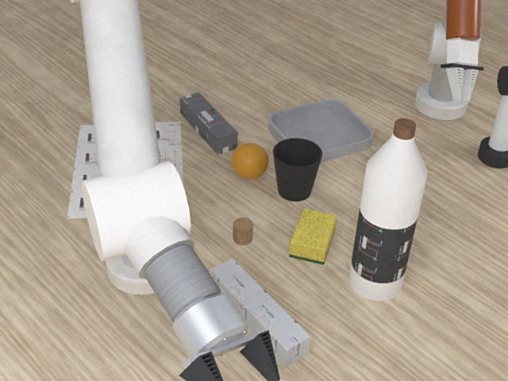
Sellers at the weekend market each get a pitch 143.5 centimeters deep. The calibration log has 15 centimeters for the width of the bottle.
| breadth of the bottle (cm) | 15 |
